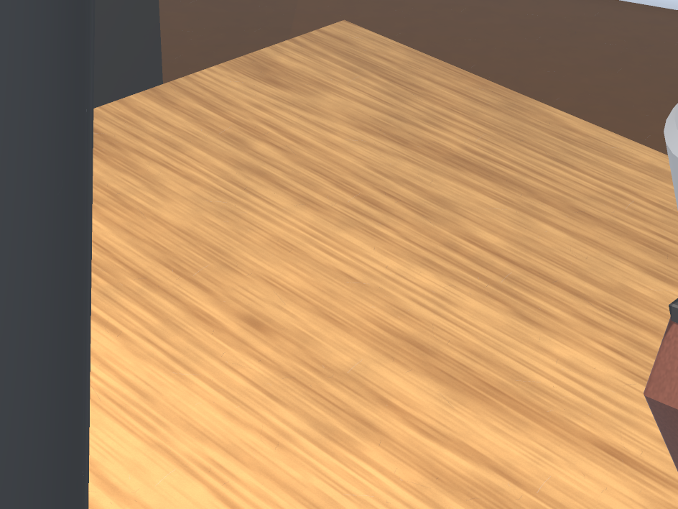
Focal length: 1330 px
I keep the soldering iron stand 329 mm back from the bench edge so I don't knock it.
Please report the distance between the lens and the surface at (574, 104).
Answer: roughly 3110 mm
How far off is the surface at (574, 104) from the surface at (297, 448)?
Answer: roughly 2444 mm
